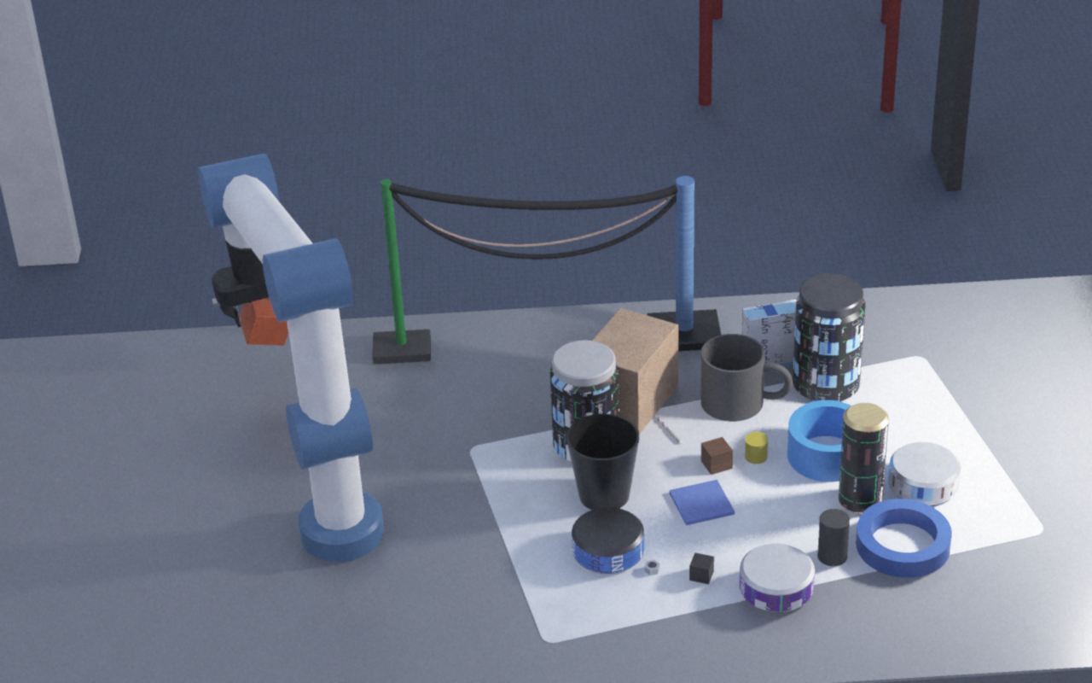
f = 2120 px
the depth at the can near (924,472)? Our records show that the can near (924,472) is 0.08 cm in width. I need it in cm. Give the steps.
0.08 cm can't be right, so I'll go by the picture.
Real size ≈ 8.3 cm
Opposite edges: (889, 465), (959, 479)
Apparent size = √((959 - 889)² + (479 - 465)²) = 71 px
Depth = focal length · real size / apparent size = 2120 · 8.3 / 71 = 247.8 cm
